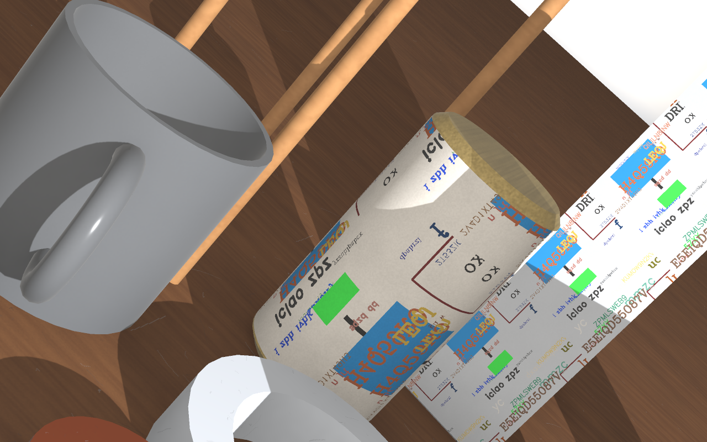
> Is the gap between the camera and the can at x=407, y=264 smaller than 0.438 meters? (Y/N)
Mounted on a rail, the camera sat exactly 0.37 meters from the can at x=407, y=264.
Y
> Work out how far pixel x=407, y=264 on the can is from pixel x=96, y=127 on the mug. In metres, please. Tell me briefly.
Straight line: 0.128 meters.
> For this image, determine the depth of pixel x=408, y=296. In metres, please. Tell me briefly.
0.373 meters.
